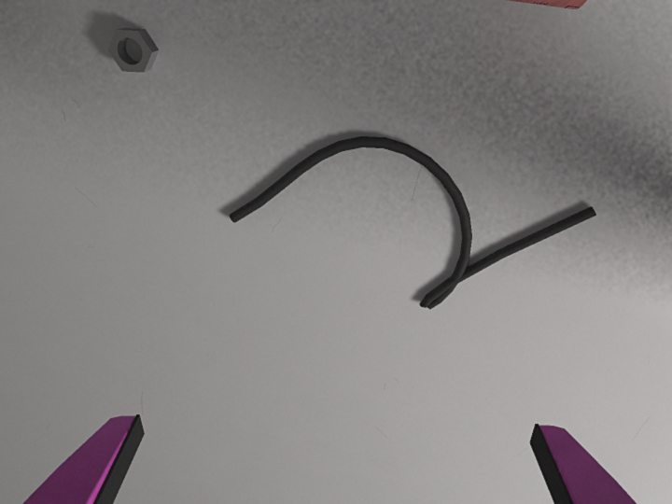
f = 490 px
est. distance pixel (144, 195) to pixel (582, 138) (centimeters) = 21
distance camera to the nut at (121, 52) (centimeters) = 20.4
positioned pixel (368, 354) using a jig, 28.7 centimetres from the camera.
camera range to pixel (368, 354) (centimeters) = 28.7
